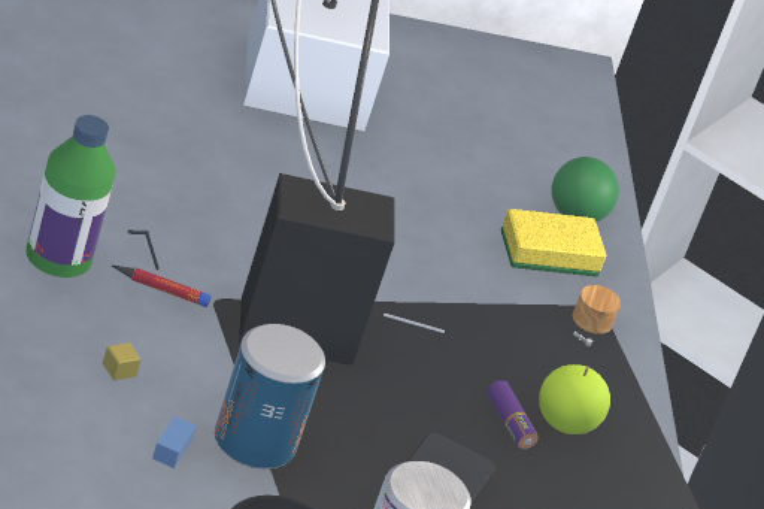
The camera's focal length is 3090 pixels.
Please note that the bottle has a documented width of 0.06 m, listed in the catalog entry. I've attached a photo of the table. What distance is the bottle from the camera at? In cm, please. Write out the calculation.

True size ≈ 6.0 cm (given)
Edges: (40, 187), (106, 203)
Size in the image = √((106 − 40)² + (203 − 187)²) = 68 px
Distance = focal length × true size ÷ size in the image = 3090 × 6.0 ÷ 68 = 272.6 cm
